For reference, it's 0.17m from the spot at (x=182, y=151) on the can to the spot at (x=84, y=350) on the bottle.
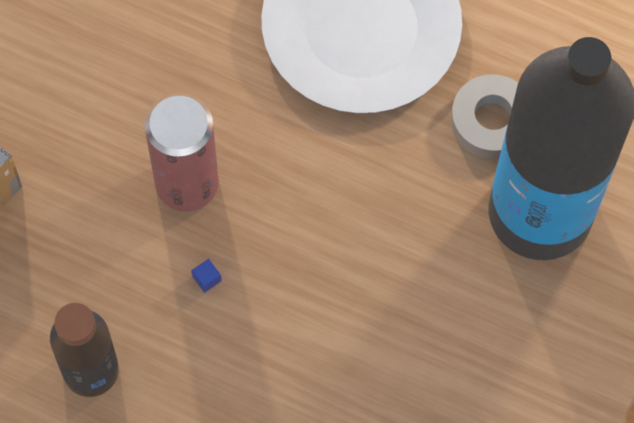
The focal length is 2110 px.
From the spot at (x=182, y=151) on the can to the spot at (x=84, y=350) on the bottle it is 0.17m.
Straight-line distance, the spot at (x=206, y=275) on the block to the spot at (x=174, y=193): 0.07m.
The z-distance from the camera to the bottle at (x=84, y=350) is 1.59m.
